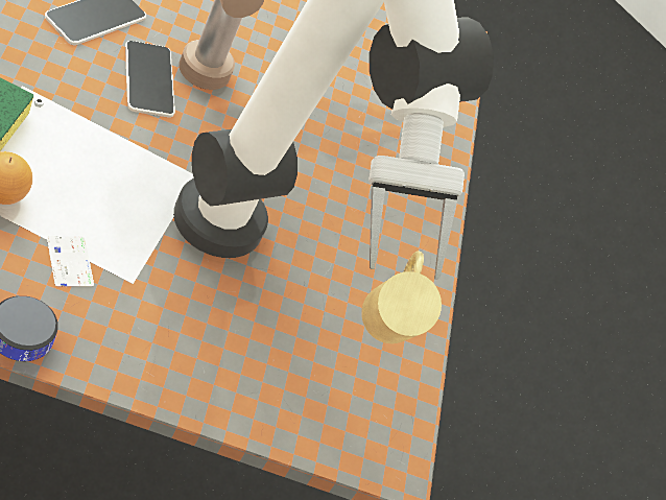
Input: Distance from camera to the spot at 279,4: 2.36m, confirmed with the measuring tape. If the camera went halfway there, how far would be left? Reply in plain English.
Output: Going by the figure you gave, it's 1.18m.
